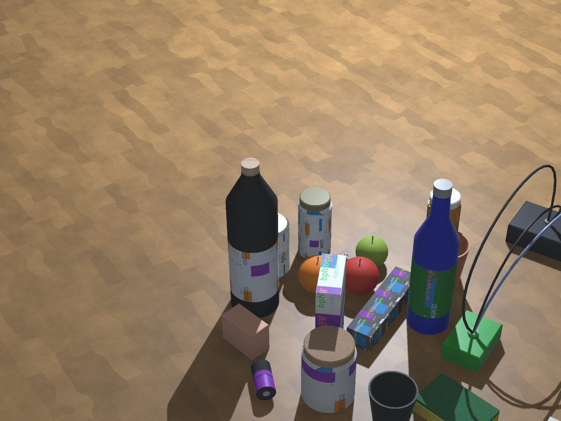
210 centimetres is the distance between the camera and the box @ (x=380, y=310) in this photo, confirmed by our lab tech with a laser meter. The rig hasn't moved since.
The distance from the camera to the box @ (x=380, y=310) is 210 centimetres.
